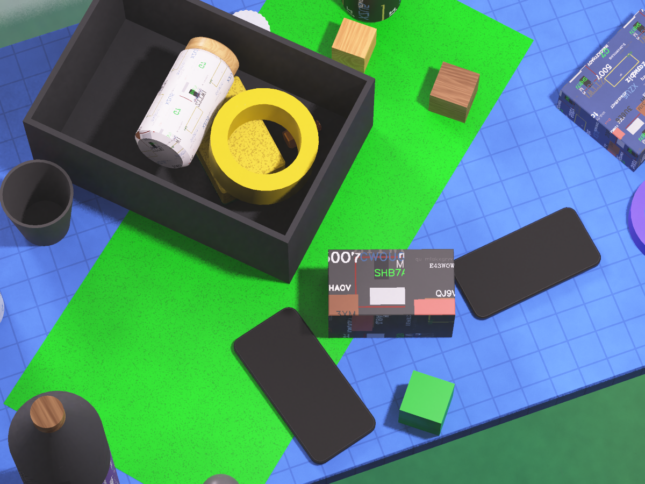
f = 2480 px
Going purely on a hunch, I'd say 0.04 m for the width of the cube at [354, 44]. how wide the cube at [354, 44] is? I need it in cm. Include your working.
Depth ~ 263.0 cm
Edge pixels: (336, 37), (372, 51)
Apparent span = sqrt((372 - 336)**2 + (51 - 37)**2) = 39 px
Actual span = depth * apparent span / focal length = 263.0 * 39 / 2480 = 4.1 cm
